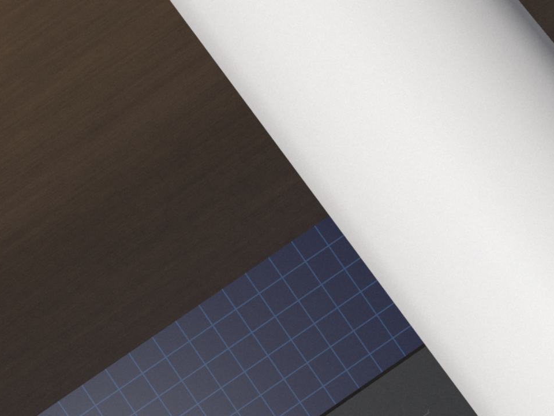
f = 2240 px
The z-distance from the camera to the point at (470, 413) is 118 centimeters.
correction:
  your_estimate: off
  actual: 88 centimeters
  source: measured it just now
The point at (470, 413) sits 88 centimeters from the camera.
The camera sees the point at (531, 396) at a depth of 36 centimeters.
